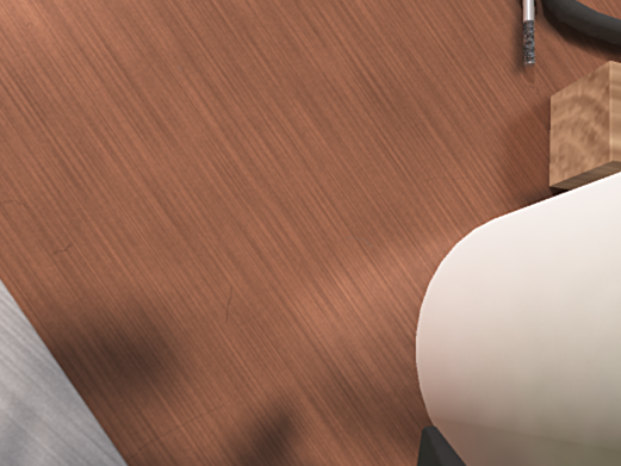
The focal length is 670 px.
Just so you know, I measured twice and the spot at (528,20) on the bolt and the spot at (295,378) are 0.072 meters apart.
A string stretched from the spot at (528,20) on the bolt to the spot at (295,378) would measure 0.072 meters.
